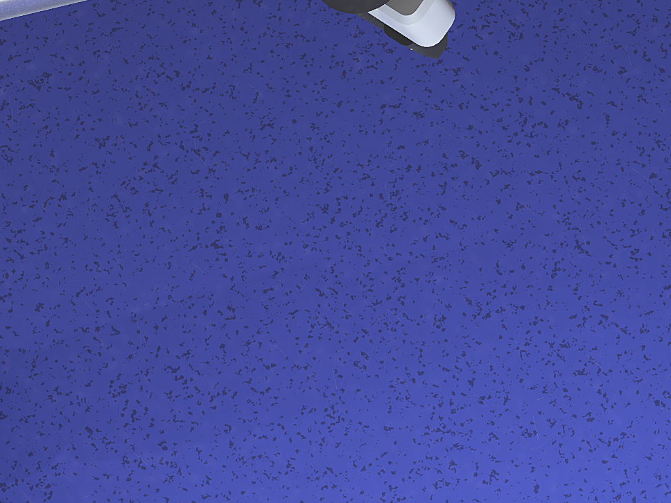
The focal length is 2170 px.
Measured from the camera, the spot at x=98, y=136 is 192 centimeters away.
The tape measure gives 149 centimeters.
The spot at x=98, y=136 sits 149 centimeters from the camera.
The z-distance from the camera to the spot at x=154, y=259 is 146 centimeters.
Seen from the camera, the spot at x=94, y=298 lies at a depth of 145 centimeters.
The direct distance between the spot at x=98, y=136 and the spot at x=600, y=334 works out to 37 centimeters.
